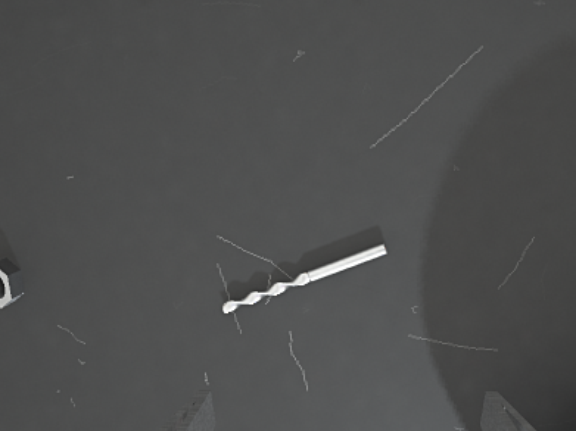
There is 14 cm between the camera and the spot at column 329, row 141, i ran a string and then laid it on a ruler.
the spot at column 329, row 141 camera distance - 14 cm
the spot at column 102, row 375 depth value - 17 cm
